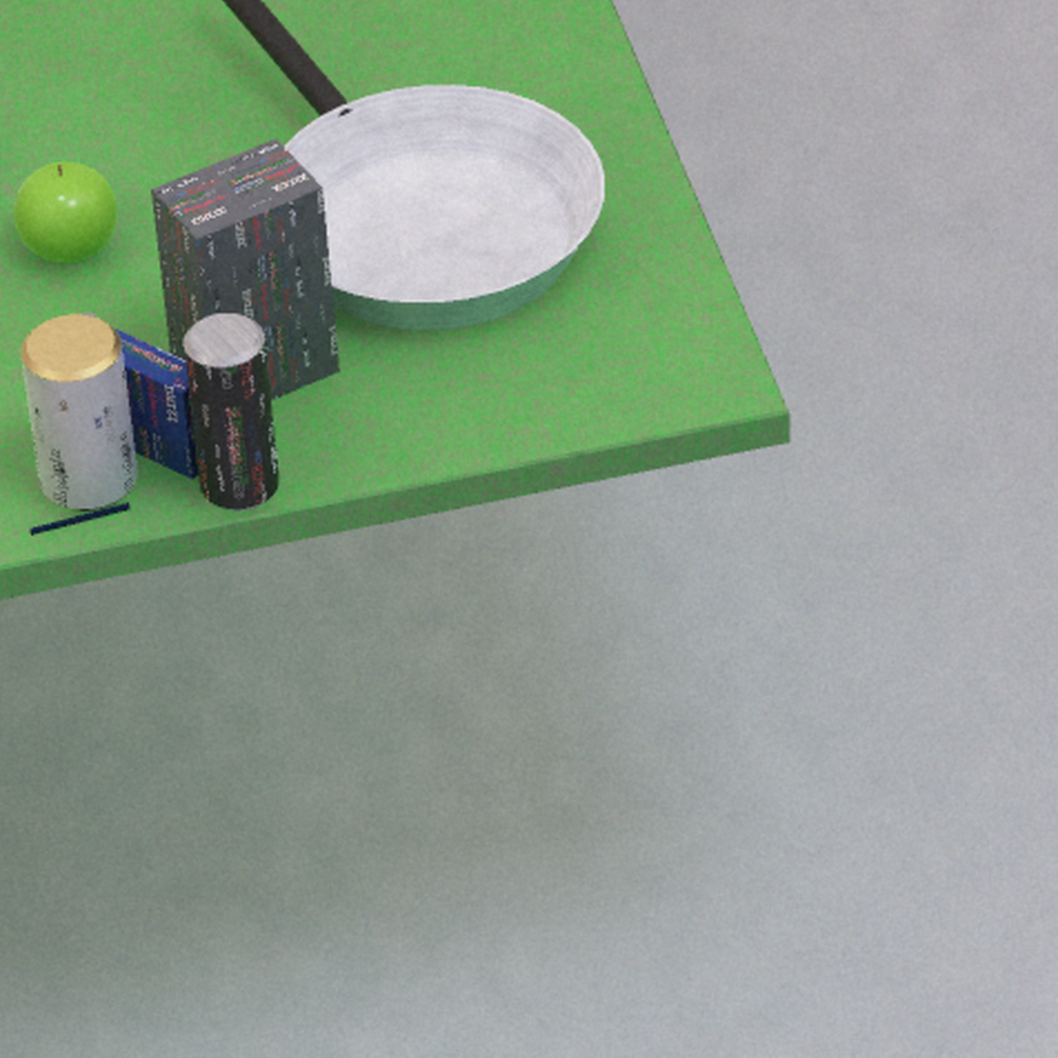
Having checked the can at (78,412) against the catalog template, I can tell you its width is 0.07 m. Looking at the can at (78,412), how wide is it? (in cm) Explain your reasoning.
True size = 7.0 cm (from the question)
There's nothing to calculate: the width is 7.0 cm.
